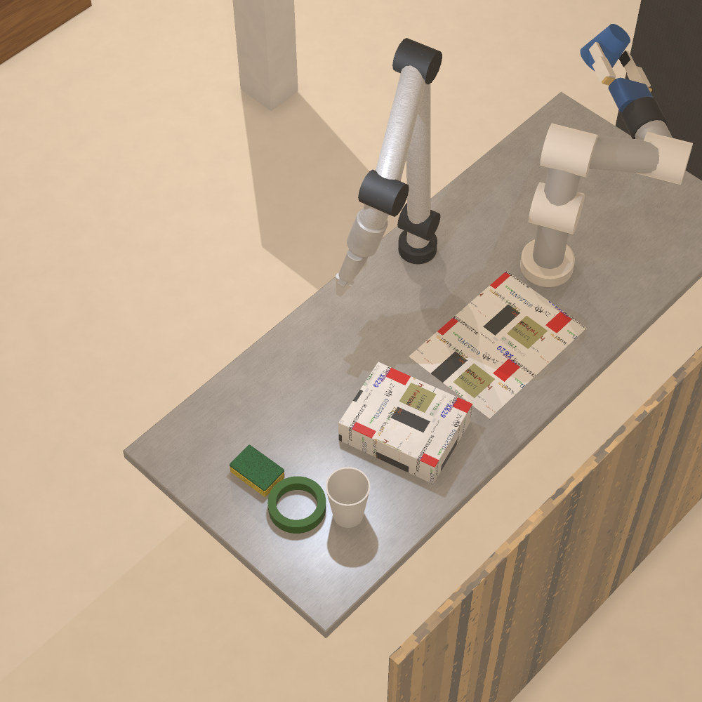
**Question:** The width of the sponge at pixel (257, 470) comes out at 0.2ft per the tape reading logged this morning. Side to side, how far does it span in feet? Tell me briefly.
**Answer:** Width-wise, the sponge at pixel (257, 470) comes in at 0.2ft.

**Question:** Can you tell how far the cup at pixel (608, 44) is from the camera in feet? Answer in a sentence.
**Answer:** Seen from the camera, the cup at pixel (608, 44) lies at a depth of 9.5ft.

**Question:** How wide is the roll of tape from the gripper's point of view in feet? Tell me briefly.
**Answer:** The roll of tape has a width of 0.3ft.

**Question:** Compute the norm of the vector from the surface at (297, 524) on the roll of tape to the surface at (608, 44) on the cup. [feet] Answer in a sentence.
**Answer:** Going straight from the surface at (297, 524) on the roll of tape to the surface at (608, 44) on the cup covers 3.7ft.

